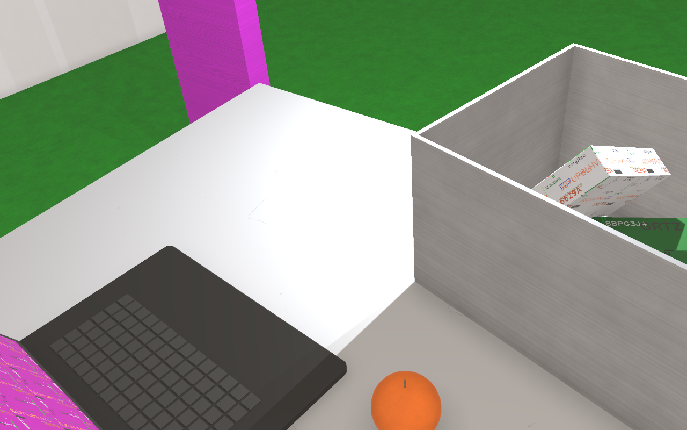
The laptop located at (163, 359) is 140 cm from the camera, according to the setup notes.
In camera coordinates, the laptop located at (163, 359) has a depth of 140 cm.
